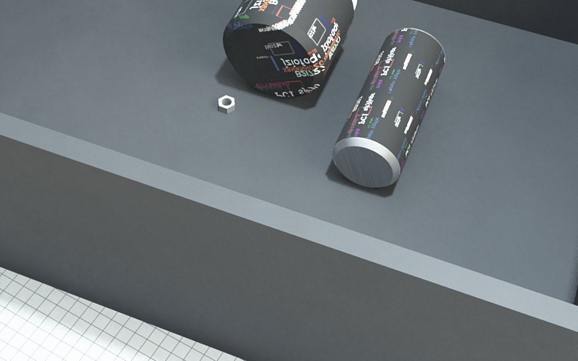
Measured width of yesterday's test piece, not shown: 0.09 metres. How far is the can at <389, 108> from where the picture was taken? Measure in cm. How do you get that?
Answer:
Actual size ≈ 5.2 cm
Endpoints: (359, 93), (420, 121)
Size in pixels = √((420 − 359)² + (121 − 93)²) = 67 px
Focal length ≈ 830 px
Distance from the camera = focal length × actual size / size in pixels = 830 × 5.2 / 67 = 64.4 cm
